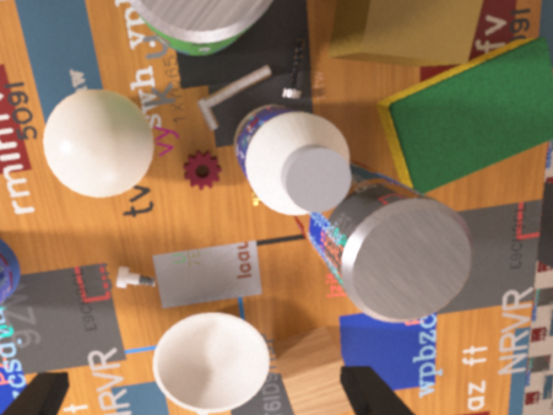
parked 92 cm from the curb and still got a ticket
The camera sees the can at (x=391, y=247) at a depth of 21.7 cm.
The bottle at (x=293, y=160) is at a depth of 19.9 cm.
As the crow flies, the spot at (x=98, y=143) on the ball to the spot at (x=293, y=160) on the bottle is 11.1 cm.
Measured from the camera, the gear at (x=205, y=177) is 30 cm away.
